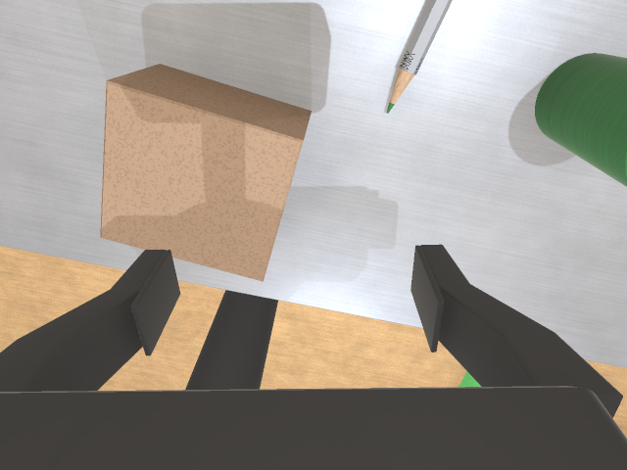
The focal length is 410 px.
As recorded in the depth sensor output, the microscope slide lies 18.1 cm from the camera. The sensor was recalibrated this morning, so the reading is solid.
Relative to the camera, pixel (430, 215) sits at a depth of 21.7 cm.
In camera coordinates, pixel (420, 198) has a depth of 21.3 cm.
